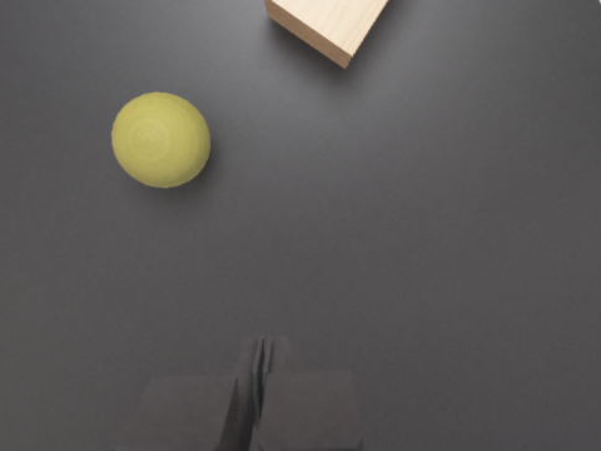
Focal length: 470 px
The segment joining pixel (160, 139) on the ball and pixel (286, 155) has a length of 66 mm.
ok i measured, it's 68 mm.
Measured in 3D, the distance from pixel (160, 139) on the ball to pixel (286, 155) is 68 mm.
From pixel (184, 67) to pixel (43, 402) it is 202 mm.
